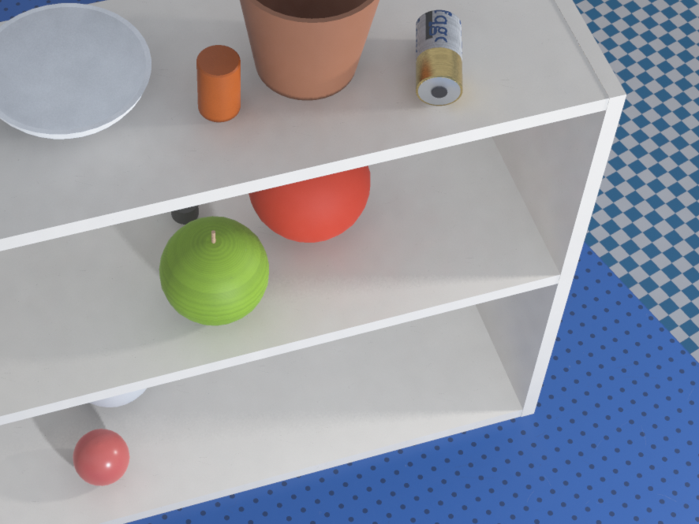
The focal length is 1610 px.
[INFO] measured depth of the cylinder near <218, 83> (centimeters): 86.1
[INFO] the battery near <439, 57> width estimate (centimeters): 2.5
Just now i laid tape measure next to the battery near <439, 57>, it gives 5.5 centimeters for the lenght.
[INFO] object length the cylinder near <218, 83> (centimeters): 4.3
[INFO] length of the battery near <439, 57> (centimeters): 5.5
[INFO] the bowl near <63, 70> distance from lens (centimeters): 90.3
